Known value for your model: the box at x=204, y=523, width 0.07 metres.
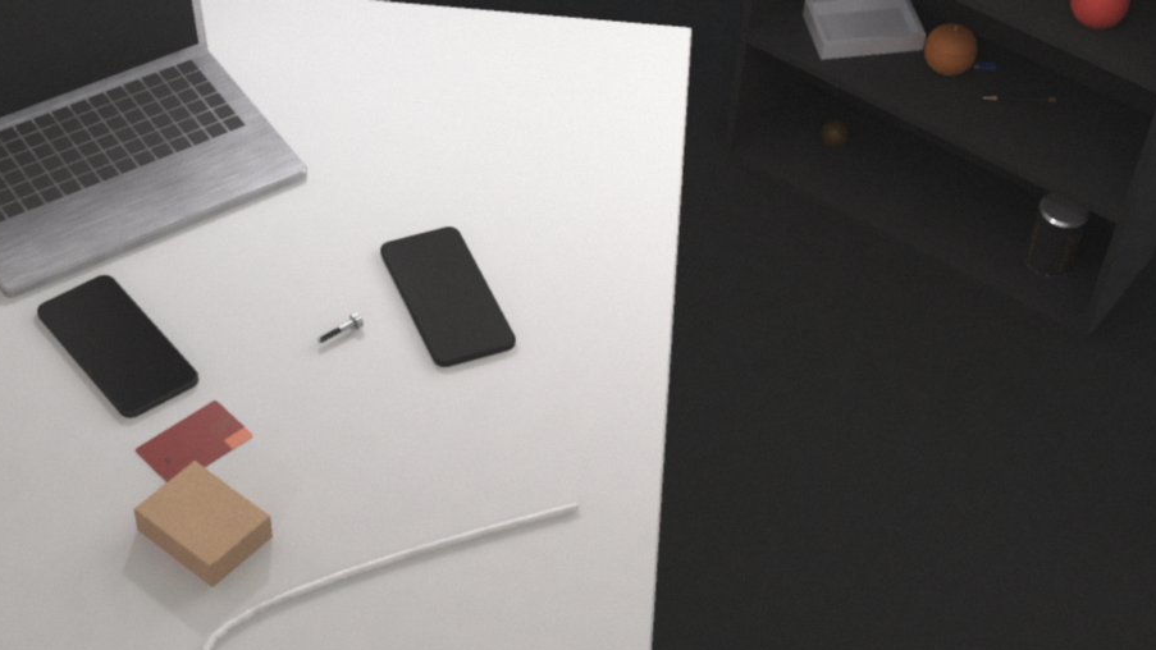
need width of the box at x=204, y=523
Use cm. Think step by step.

Actual size = 7.0 cm, as given
So the width is 7.0 cm.
